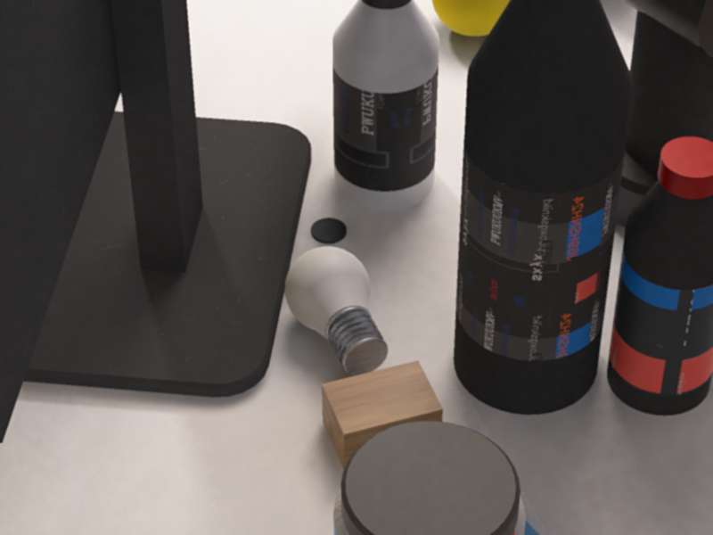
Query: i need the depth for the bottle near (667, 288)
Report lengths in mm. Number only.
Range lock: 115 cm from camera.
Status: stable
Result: 1150
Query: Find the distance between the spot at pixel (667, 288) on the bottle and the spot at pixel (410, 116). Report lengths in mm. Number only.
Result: 259
